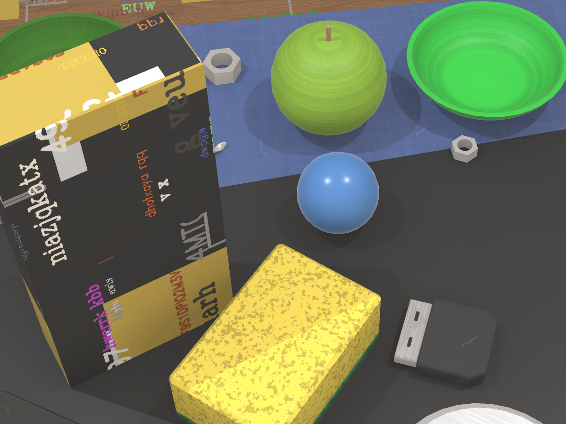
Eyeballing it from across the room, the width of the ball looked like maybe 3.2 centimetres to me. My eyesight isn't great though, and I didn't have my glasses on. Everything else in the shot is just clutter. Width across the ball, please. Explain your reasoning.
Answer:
Distance from the camera ≈ 61.3 cm
Edge pixels: (297, 193), (378, 193)
Span in the image = 378 - 297 = 81 px
Focal length ≈ 1190 px
True span = distance from the camera * span in the image / focal length = 61.3 * 81 / 1190 = 4.2 cm
